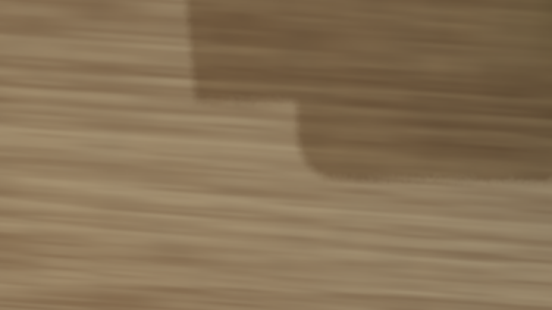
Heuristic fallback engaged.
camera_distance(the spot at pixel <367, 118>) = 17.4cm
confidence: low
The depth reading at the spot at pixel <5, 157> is 13.8cm.
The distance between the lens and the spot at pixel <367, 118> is 12.4cm.
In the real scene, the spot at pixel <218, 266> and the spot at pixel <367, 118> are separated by 5cm, point to point.
